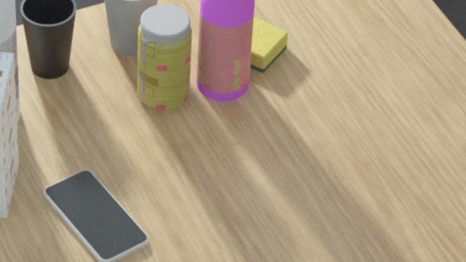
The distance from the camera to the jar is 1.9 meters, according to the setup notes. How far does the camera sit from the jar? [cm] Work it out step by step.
Distance from the camera = 190.0 cm (your figure)
Answer: 190.0 cm
